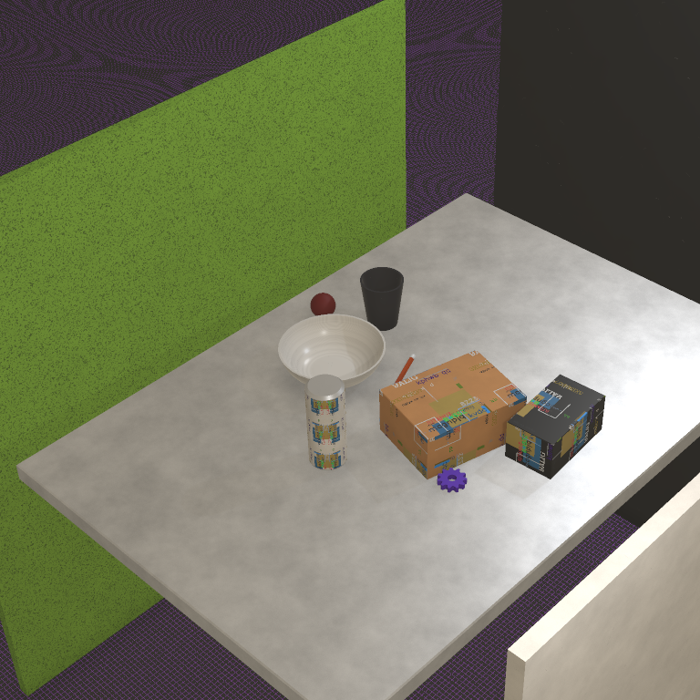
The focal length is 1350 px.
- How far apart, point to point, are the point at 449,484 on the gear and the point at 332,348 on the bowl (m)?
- approximately 0.34 m
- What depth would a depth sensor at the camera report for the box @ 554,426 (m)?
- approximately 1.82 m
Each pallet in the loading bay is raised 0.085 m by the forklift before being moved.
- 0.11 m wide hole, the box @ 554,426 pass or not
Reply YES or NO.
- YES
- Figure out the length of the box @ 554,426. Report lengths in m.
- approximately 0.15 m
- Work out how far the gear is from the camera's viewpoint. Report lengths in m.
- approximately 1.82 m
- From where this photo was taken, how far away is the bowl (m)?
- approximately 2.05 m
